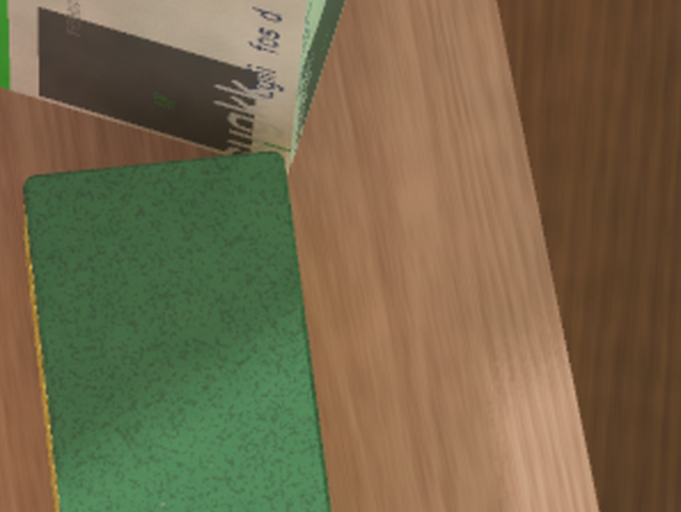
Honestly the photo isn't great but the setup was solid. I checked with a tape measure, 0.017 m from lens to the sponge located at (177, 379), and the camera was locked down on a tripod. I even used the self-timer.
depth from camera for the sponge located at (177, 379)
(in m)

It looks closer to 1.1 m, so I'd double-check that 0.017 m.

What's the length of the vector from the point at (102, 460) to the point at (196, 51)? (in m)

~0.09 m

